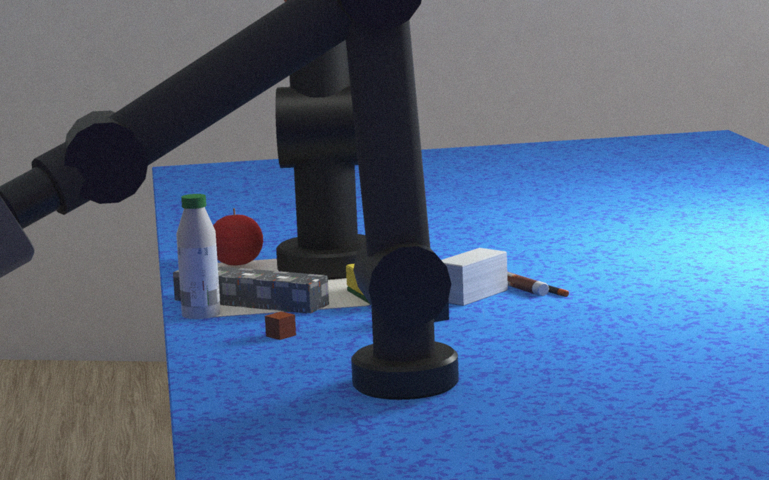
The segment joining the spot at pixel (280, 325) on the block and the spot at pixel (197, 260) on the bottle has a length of 0.16m.
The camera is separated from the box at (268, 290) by 2.15m.
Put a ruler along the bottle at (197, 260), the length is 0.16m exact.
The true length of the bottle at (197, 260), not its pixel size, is 0.16m.
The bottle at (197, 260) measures 0.05m across.
